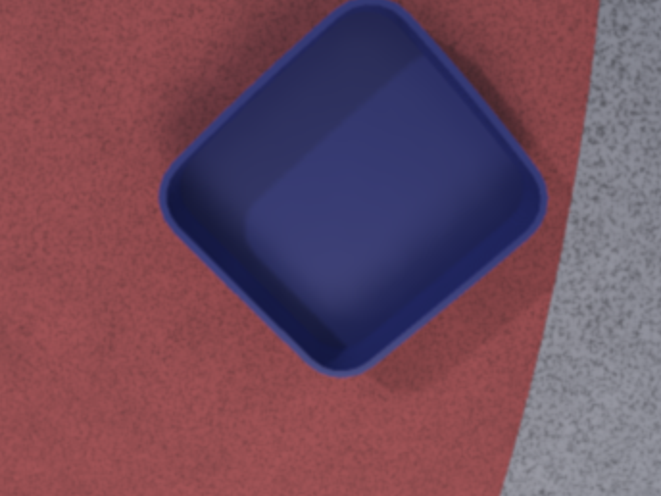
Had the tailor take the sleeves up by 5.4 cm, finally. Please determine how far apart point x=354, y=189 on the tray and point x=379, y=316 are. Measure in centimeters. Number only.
9
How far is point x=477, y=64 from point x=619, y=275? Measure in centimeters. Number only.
97.8
